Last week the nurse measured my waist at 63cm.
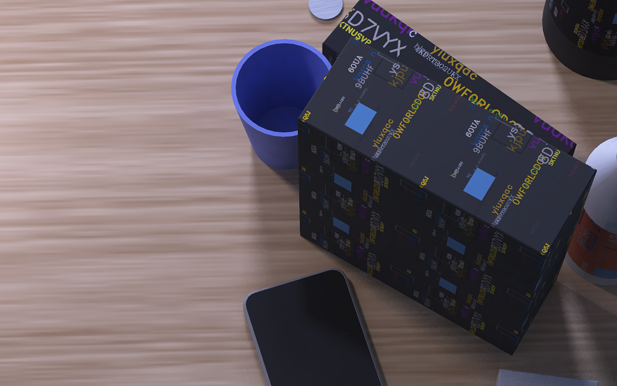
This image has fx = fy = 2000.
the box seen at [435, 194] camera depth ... 115.2cm
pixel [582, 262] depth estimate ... 132.9cm
